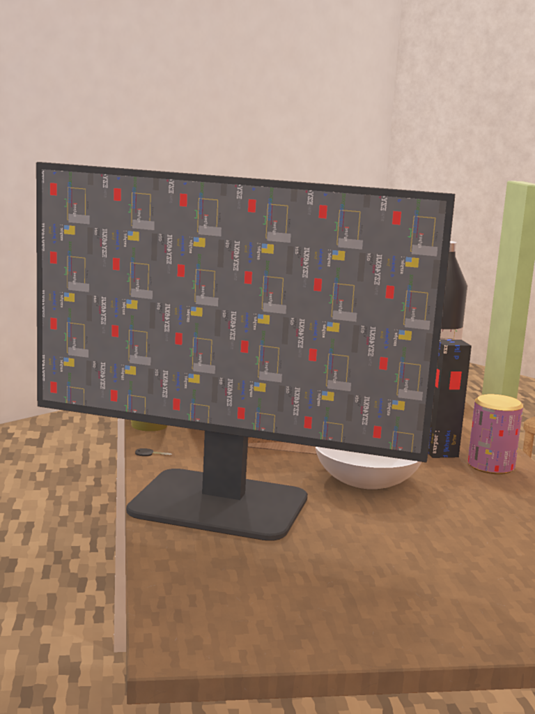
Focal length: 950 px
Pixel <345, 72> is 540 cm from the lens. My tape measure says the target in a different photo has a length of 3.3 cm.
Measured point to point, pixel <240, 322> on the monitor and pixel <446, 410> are 46.6 cm apart.
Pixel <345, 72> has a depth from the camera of 540 cm.
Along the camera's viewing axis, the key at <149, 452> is 152.6 cm out.
